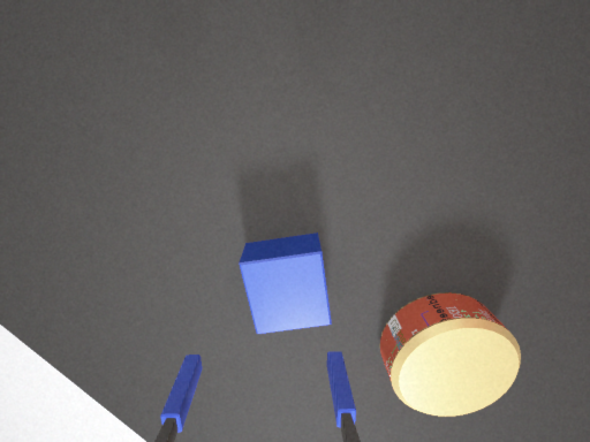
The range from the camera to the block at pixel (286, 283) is 17.5 cm.
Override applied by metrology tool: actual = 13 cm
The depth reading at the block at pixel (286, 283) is 13 cm.
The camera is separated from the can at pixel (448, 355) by 13.9 cm.
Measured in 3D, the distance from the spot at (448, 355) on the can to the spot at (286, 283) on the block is 8.5 cm.
